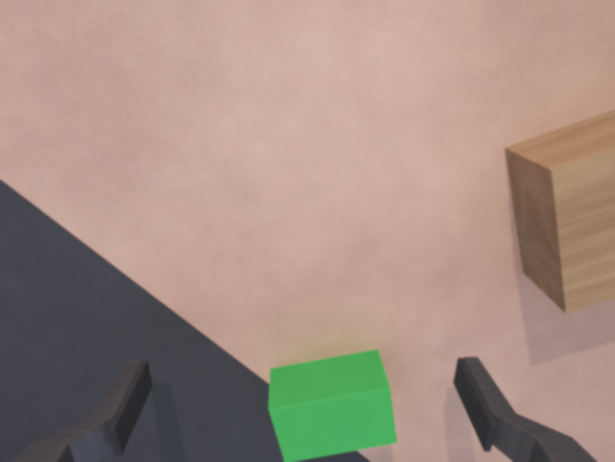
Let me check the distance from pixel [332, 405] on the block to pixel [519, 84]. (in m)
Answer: 0.117 m
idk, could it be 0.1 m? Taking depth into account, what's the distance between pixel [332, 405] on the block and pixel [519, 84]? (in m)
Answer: 0.117 m
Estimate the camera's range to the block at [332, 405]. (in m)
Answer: 0.141 m
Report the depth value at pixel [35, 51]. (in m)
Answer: 0.11 m
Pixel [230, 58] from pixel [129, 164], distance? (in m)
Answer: 0.043 m
